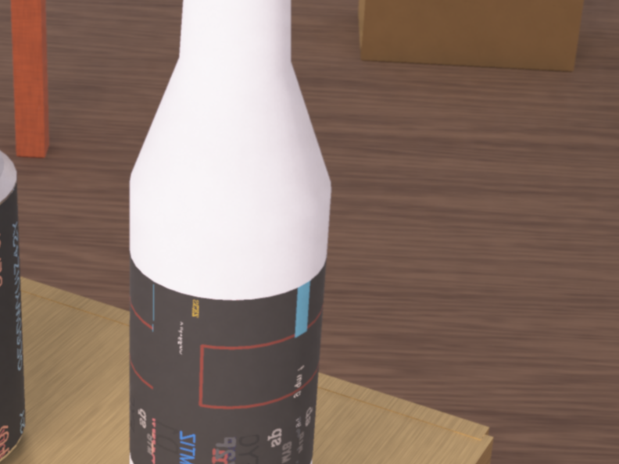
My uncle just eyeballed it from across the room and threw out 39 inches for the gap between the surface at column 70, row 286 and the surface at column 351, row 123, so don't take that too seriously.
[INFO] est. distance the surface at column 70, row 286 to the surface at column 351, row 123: 29.2 inches
